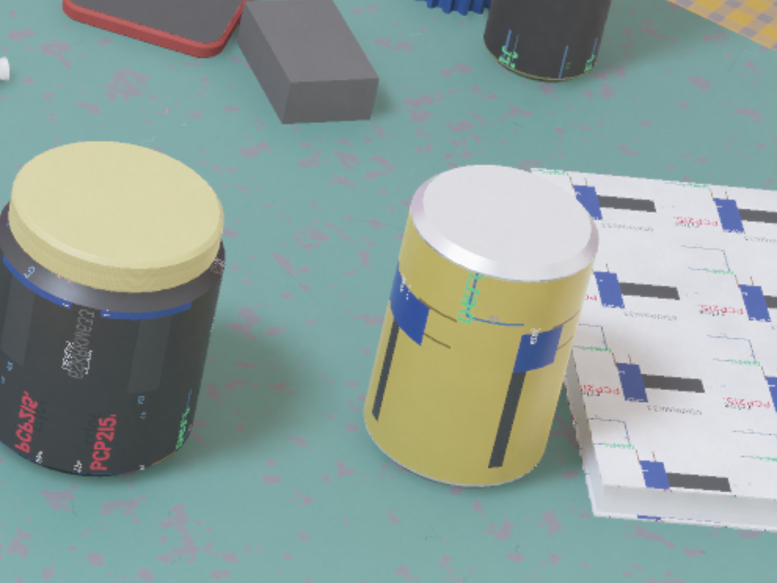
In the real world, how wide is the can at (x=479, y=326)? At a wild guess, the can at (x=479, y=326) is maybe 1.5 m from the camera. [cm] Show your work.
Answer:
Depth ≈ 157.2 cm
Endpoints: (387, 303), (570, 349)
Span in pixels = √((570 - 387)² + (349 - 303)²) = 189 px
Focal length ≈ 4040 px
Physical span = depth × span in pixels / focal length = 157.2 × 189 / 4040 = 7.4 cm
